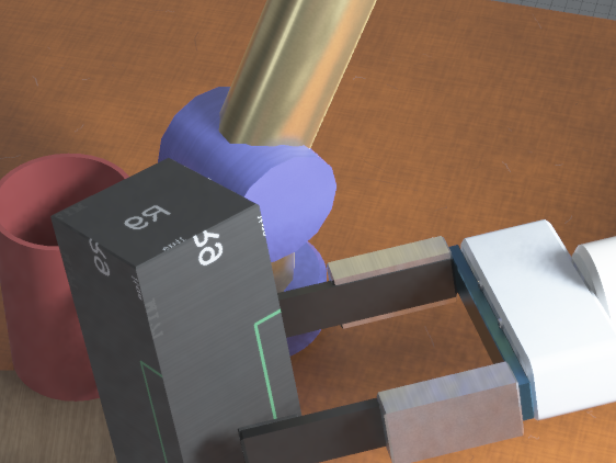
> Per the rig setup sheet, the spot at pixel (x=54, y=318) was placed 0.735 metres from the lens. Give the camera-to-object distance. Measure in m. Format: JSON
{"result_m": 0.735}
